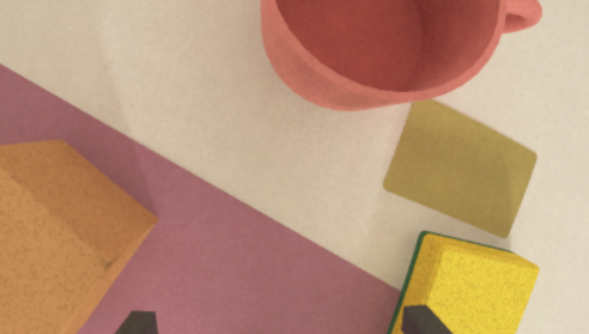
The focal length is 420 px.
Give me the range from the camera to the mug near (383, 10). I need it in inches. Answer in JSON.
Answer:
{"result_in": 7.9}
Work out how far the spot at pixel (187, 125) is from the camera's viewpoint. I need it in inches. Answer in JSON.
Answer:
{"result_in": 8}
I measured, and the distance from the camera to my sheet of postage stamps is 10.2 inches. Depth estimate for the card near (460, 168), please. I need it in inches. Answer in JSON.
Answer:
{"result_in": 8.4}
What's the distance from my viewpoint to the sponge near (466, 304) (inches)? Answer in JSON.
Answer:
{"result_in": 7.4}
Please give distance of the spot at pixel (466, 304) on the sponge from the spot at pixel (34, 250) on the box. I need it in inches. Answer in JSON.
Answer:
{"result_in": 7.7}
